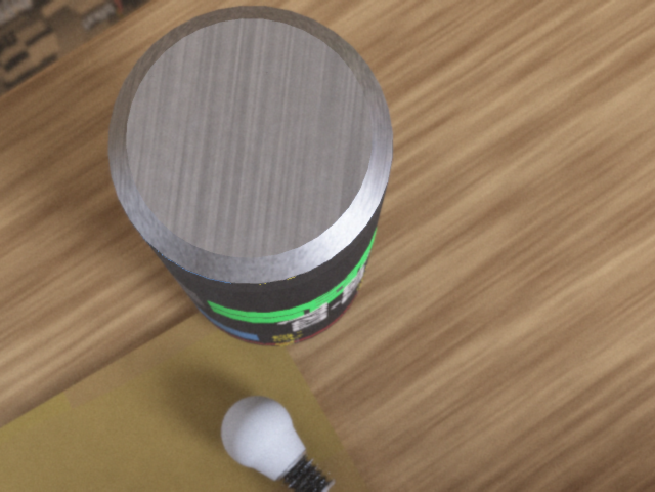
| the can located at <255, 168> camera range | 22.6 cm |
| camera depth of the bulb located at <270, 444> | 33.2 cm |
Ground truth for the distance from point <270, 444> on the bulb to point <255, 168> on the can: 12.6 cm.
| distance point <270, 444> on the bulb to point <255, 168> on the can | 12.6 cm |
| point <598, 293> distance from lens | 36.2 cm |
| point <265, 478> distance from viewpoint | 35 cm |
